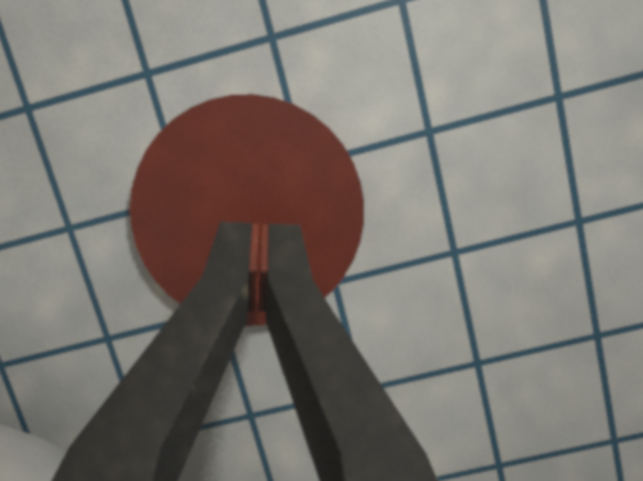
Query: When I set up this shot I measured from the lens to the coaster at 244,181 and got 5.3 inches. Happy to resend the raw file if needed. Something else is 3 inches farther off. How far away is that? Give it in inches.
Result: 8.3
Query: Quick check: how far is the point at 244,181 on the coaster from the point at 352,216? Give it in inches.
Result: 1.7
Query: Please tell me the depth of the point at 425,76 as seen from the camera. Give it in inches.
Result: 5.4
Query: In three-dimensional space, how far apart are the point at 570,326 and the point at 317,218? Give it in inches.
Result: 4.3
